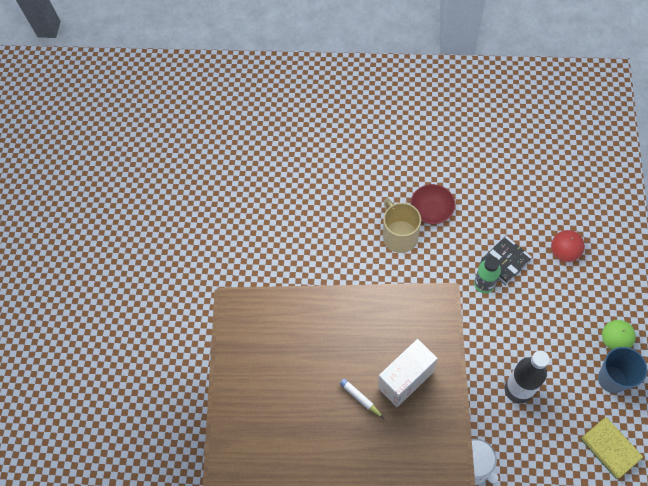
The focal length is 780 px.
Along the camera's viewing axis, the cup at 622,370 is 1.63 metres out.
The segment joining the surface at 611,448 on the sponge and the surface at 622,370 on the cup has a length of 0.17 metres.
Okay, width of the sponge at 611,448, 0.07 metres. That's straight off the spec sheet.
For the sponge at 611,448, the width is 0.07 metres.
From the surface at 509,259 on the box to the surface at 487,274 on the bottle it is 0.11 metres.
